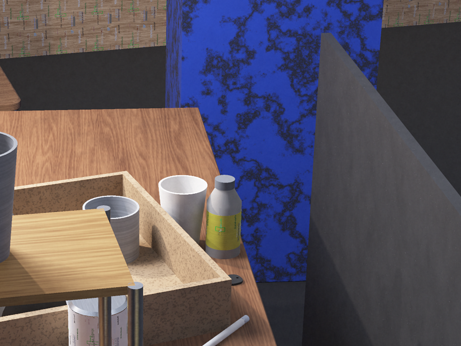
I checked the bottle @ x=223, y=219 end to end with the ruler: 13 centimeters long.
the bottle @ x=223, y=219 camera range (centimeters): 175
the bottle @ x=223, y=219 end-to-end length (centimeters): 13
